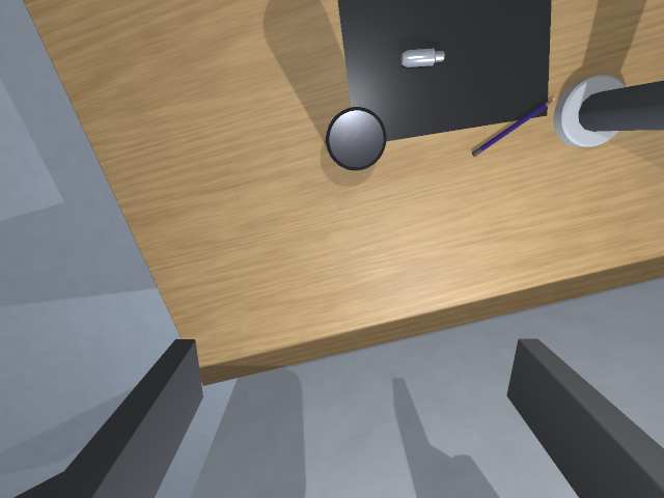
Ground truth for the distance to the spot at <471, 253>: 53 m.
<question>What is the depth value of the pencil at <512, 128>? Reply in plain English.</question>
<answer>Roughly 46.6 cm.</answer>
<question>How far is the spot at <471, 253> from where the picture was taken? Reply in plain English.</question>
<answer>I think there's been a mix-up: it looks like 52.8 cm, not 53 m.</answer>
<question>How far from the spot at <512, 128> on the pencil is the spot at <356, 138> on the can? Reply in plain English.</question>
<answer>Somewhere around 25.3 cm.</answer>
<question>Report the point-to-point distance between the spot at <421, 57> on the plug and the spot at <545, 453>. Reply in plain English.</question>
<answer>About 53.2 cm, straight-line.</answer>
